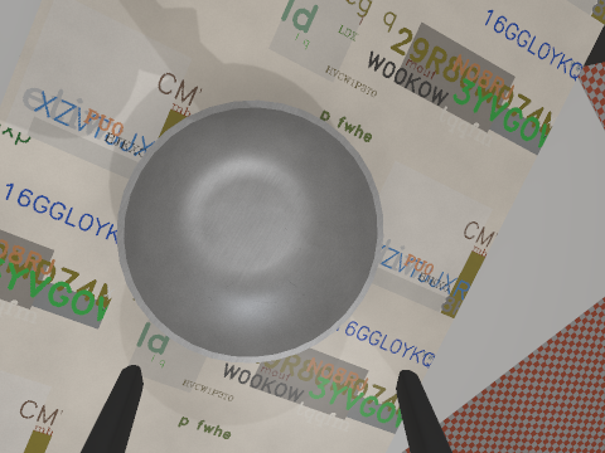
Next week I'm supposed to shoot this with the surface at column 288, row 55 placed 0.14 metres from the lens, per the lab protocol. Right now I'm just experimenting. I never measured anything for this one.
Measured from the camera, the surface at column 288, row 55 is 0.23 metres away.
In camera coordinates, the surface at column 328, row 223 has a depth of 0.24 metres.
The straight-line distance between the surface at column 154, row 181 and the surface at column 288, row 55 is 0.09 metres.
